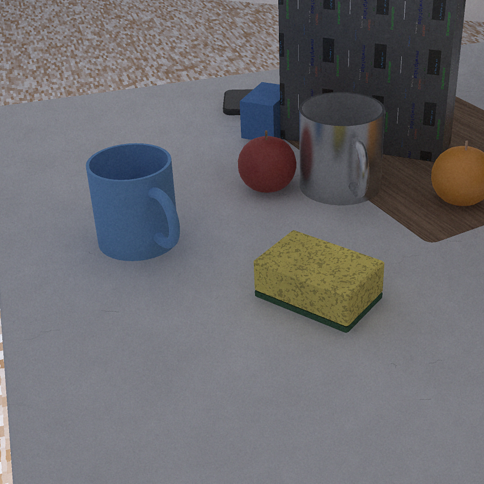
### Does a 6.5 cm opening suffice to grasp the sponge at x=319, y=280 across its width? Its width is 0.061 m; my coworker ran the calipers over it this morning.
Yes

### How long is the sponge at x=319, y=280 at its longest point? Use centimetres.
The span of the sponge at x=319, y=280 along its longest direction is 9.7 cm.

